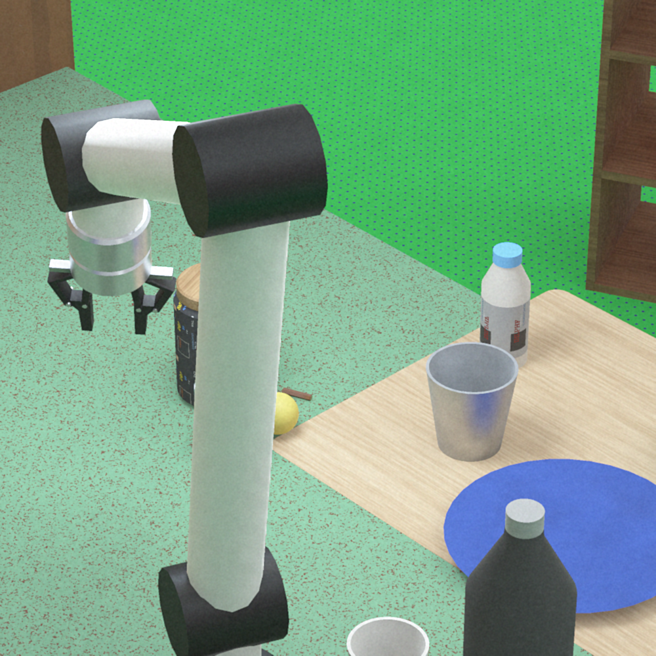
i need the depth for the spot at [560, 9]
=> Approx. 5.05 m
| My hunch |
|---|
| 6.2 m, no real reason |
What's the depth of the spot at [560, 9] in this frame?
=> Approx. 5.05 m
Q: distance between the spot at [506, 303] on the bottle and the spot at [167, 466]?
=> Approx. 0.39 m
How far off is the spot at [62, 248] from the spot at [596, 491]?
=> Approx. 0.73 m
